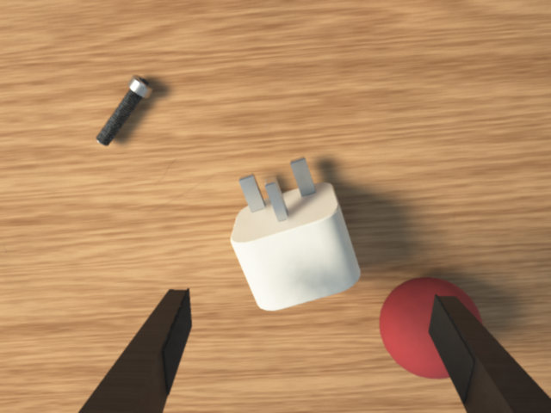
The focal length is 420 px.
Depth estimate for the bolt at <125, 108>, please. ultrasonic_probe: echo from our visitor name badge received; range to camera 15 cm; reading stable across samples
16.8 cm
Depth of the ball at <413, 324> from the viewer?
16.8 cm
